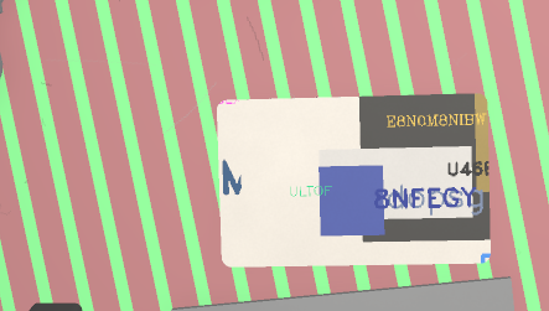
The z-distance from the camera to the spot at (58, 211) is 26.4 cm.
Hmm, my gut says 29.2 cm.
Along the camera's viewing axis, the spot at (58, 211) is 26.4 cm out.
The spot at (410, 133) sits 24.8 cm from the camera.
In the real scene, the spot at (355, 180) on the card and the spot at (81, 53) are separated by 9.8 cm, point to point.
